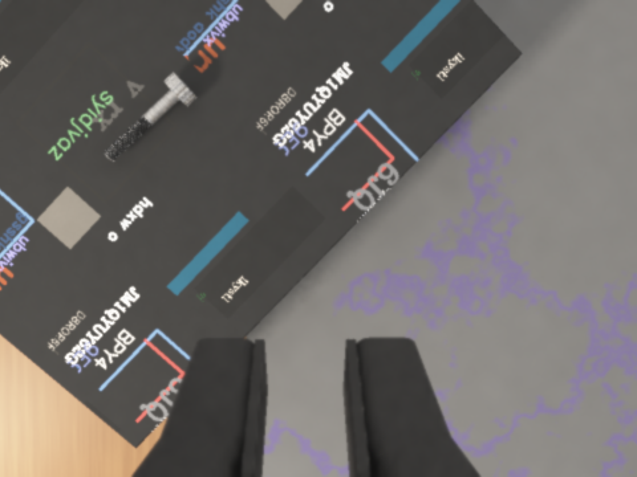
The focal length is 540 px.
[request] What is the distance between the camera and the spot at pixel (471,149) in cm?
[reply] 26.8cm
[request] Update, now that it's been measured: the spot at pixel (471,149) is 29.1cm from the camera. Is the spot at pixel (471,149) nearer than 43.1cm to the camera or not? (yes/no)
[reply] yes
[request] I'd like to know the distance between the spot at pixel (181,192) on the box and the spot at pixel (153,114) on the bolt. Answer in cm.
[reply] 3.3cm
